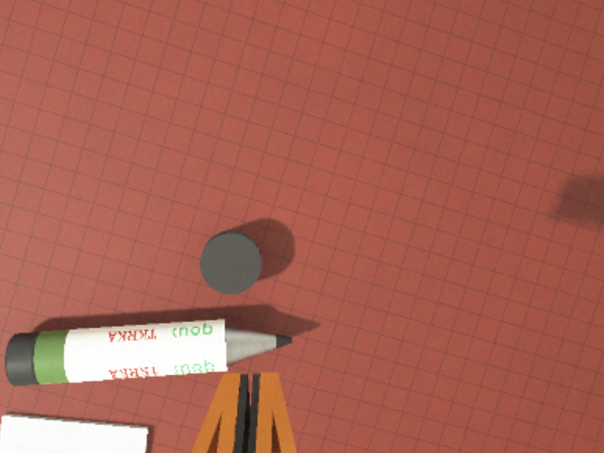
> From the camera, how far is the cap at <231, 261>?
approximately 234 mm
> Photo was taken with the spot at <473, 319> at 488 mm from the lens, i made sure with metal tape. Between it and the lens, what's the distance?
488 mm
